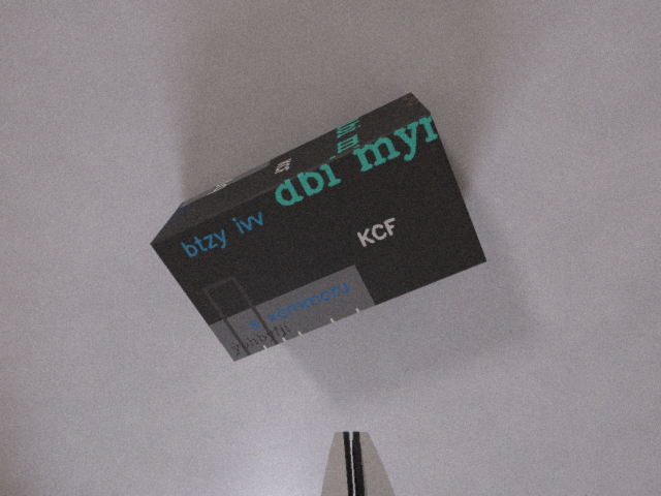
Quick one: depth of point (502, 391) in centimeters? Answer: around 27.8 centimetres
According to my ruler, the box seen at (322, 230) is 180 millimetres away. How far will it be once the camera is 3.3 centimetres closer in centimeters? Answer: 14.7 centimetres
